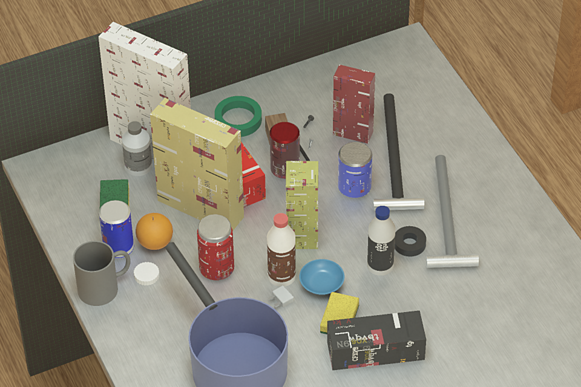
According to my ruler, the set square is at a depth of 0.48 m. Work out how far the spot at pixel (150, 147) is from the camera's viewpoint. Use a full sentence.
The depth at the spot at pixel (150, 147) is 4.34 m.

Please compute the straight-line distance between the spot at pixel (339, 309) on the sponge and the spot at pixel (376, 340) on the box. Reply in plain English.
Straight-line distance, the spot at pixel (339, 309) on the sponge to the spot at pixel (376, 340) on the box: 0.14 m.

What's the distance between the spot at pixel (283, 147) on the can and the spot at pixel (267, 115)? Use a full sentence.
Measured point to point, the spot at pixel (283, 147) on the can and the spot at pixel (267, 115) are 0.17 m apart.

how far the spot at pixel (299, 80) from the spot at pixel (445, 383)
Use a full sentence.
The 3D distance between the spot at pixel (299, 80) and the spot at pixel (445, 383) comes to 0.92 m.

